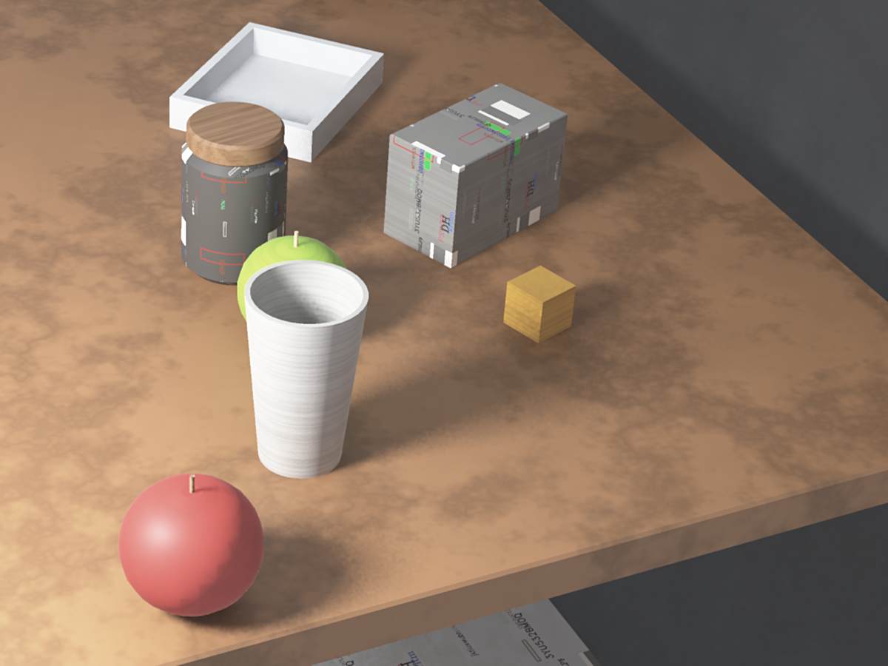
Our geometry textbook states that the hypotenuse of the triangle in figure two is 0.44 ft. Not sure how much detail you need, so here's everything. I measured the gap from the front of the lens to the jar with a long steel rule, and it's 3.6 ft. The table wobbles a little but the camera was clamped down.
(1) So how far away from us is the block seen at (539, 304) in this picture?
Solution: 3.6 ft
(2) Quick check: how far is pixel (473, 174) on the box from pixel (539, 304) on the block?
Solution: 0.3 ft
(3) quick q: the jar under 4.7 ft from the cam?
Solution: yep
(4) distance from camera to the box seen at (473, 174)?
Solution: 3.7 ft
